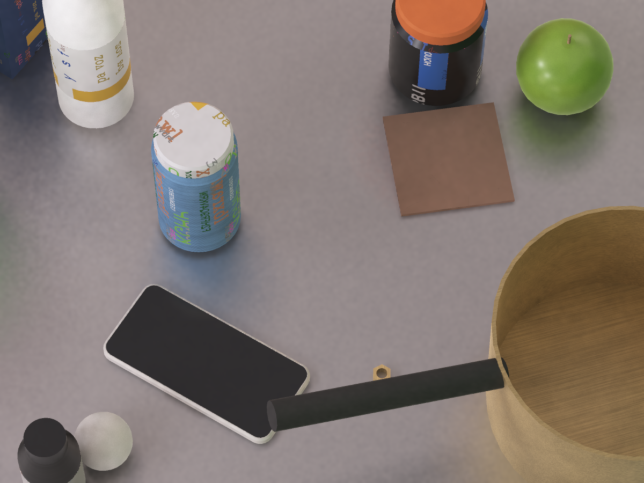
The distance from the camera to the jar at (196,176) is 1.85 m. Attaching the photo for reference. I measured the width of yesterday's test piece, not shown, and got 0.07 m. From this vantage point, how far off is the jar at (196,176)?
1.85 m
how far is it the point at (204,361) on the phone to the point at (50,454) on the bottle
0.18 m
